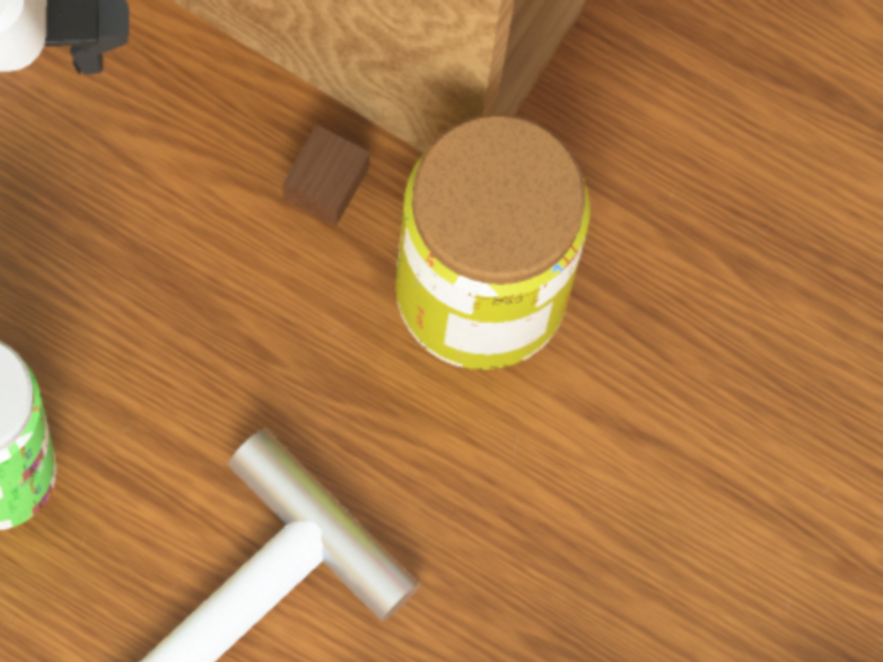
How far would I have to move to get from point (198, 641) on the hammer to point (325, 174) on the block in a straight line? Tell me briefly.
Estimated: 0.25 m.
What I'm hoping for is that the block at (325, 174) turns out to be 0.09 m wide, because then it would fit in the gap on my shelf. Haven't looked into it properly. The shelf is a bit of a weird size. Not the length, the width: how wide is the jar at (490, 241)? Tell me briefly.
Roughly 0.08 m.
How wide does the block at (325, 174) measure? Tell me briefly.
About 0.03 m across.
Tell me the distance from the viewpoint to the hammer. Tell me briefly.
1.78 m from the camera.
